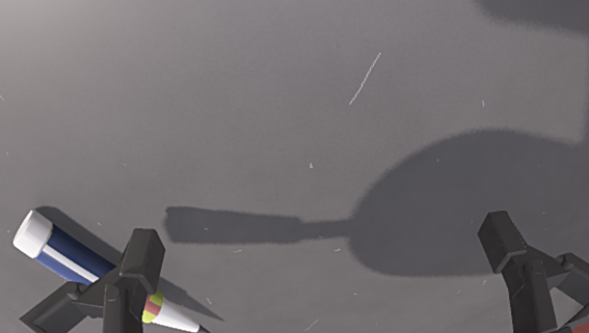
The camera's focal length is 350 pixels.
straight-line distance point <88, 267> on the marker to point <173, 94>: 8.5cm.
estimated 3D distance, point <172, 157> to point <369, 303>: 12.8cm.
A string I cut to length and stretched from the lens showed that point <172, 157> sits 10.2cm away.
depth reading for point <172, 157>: 10.2cm.
